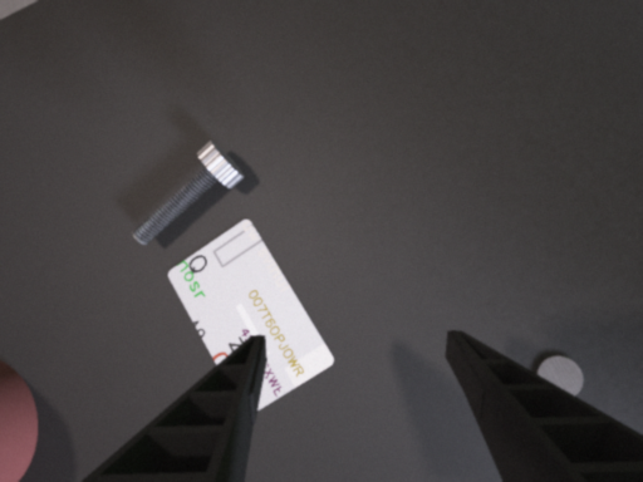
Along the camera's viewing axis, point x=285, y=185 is 20.8 centimeters out.
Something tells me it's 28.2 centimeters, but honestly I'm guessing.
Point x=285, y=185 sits 20.8 centimeters from the camera.
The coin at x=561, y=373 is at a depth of 17.6 centimeters.
